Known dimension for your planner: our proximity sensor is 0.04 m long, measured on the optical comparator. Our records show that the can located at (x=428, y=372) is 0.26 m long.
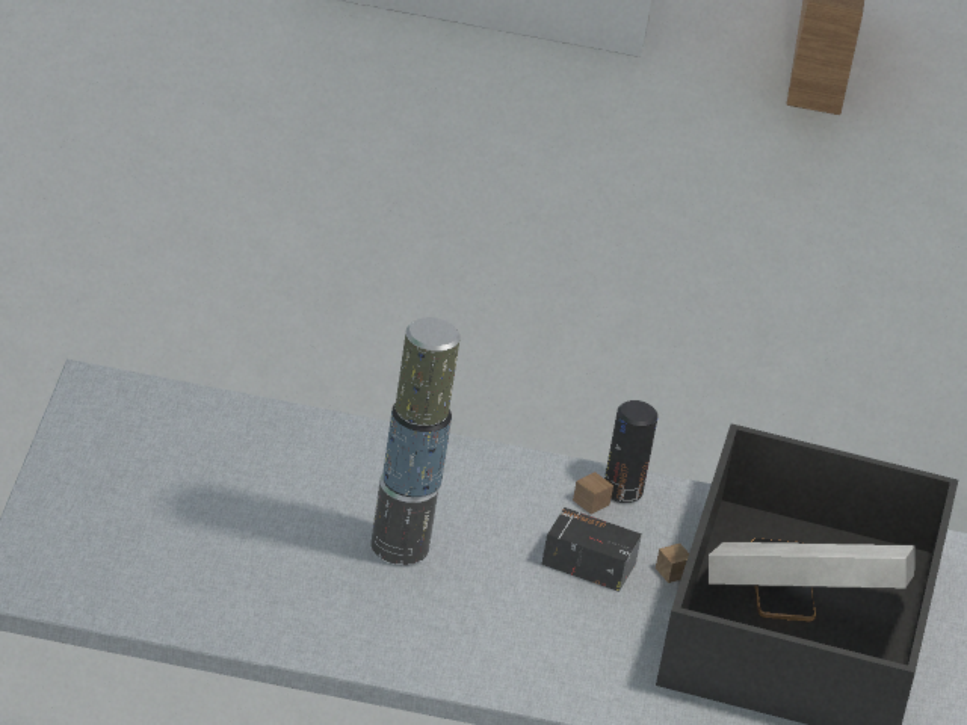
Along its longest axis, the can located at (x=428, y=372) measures 0.26 m.
